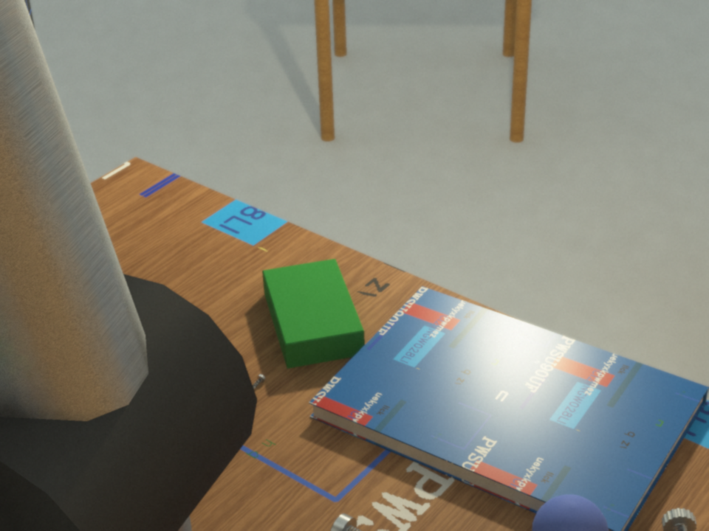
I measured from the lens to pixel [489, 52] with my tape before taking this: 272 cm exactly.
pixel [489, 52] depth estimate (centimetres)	272
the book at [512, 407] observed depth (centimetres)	77
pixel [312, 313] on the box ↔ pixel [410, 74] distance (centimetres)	186
